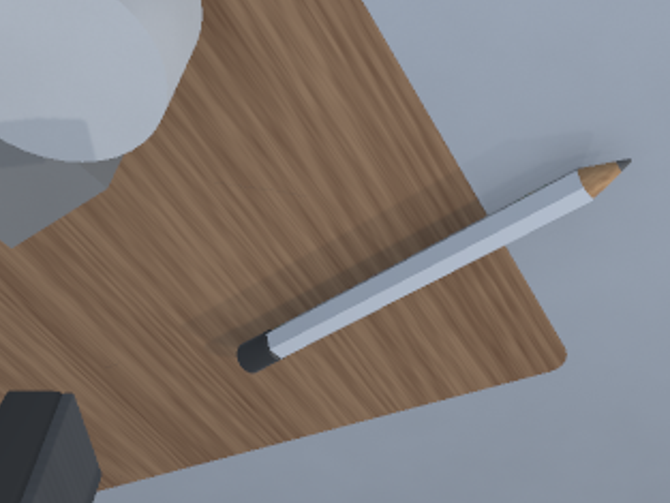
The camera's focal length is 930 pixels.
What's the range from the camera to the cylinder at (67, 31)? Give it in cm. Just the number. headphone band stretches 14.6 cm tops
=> 20.5
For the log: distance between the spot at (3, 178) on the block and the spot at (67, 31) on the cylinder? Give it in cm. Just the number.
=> 6.5
